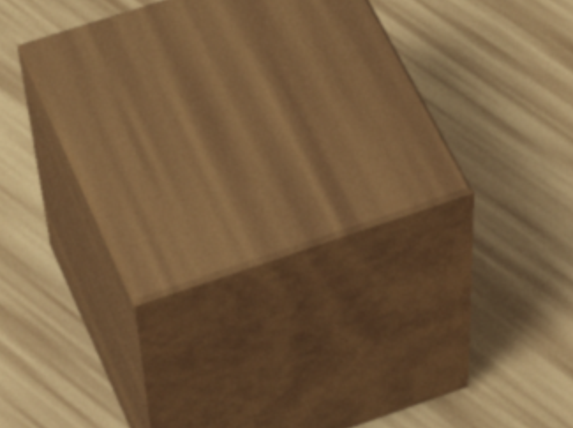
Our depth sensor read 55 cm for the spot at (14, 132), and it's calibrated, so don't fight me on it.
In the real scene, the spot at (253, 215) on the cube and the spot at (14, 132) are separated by 9.8 cm, point to point.
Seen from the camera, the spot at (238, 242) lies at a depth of 46.2 cm.
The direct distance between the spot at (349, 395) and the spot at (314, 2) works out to 6.7 cm.
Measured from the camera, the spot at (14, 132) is 55 cm away.
